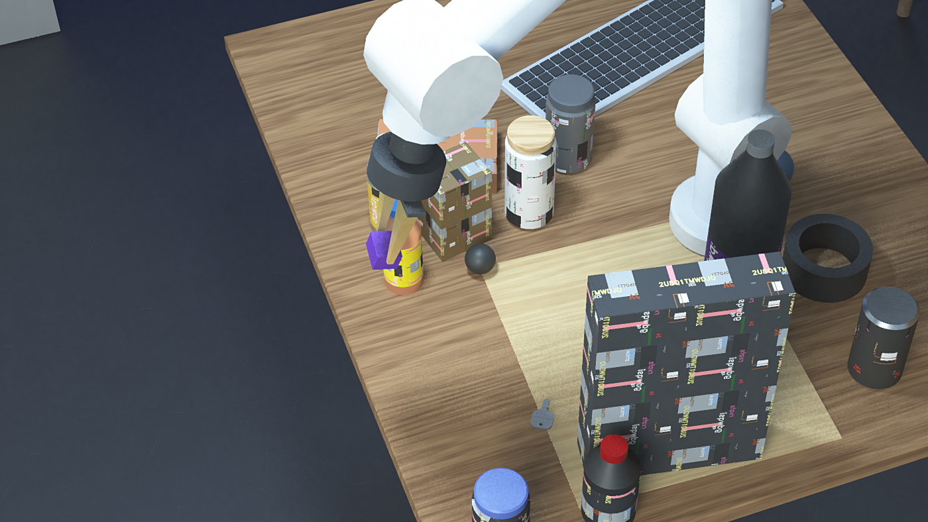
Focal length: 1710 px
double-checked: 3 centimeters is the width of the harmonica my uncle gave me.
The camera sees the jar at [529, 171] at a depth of 215 centimeters.
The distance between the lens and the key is 203 centimeters.
